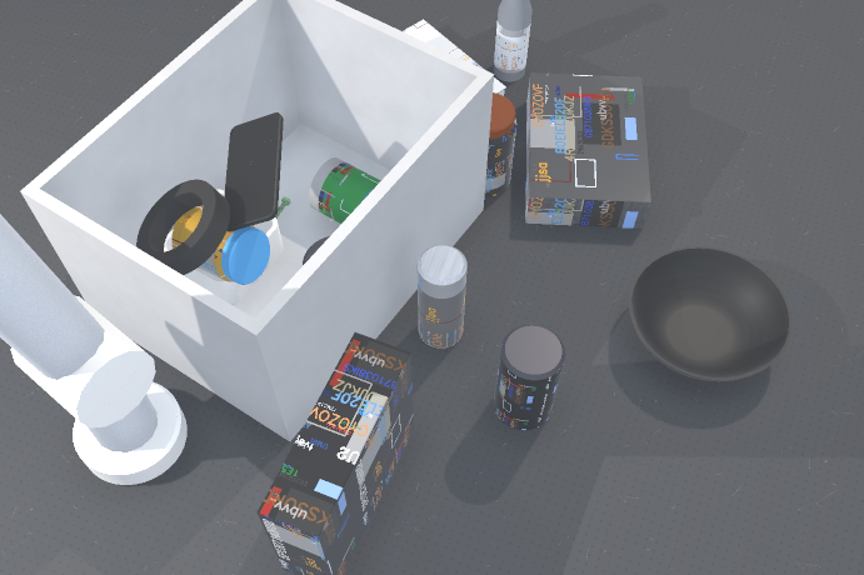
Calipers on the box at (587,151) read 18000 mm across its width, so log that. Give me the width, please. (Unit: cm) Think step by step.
18000 mm can't be right, so I'll go by the picture.
Distance: about 113.1 cm
Opposite edges: (526, 149), (646, 151)
Apparent size = sqrt((646 - 526)^2 + (151 - 149)^2) = 120 px
Focal length: about 890 px
True size = distance * apparent size / focal length = 113.1 * 120 / 890 = 15.2 cm
